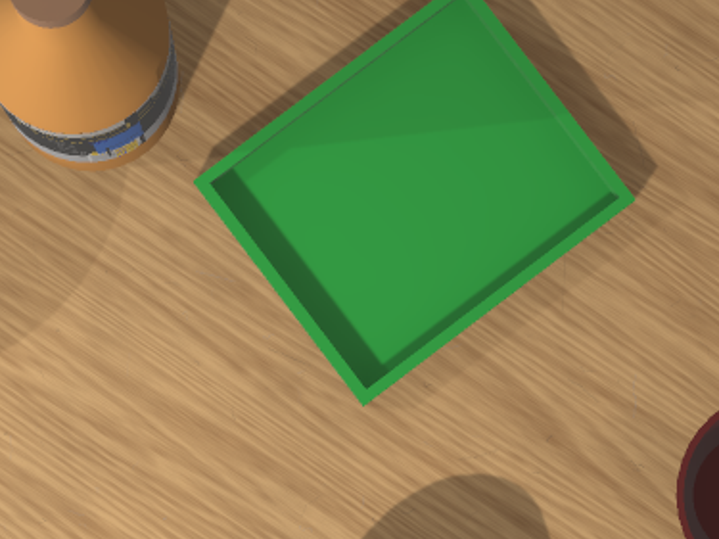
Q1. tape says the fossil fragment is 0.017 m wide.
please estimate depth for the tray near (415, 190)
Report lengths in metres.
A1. 1.51

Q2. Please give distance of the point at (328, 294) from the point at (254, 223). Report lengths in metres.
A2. 0.04

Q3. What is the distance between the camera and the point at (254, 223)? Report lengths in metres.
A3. 1.5

